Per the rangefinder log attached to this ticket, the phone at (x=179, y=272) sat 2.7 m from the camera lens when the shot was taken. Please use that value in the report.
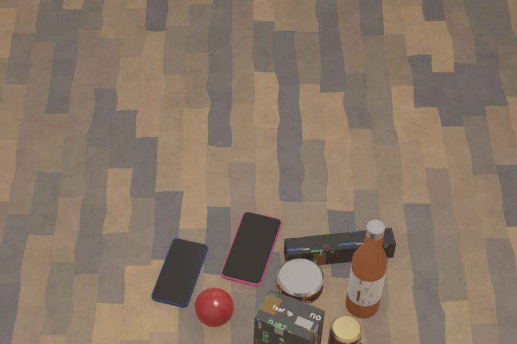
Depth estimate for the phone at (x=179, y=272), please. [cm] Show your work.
Depth = 270.0 cm (from the question)
There's nothing to calculate: the depth is 270.0 cm.
